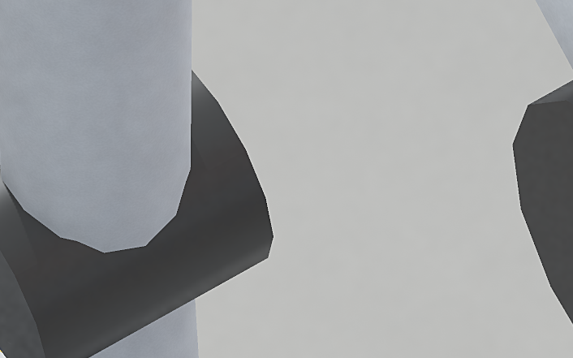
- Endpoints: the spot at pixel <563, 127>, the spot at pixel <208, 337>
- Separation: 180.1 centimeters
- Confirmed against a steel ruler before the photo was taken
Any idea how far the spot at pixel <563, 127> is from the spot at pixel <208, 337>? 180.1 centimeters
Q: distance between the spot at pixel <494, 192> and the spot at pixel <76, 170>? 143.7 centimeters
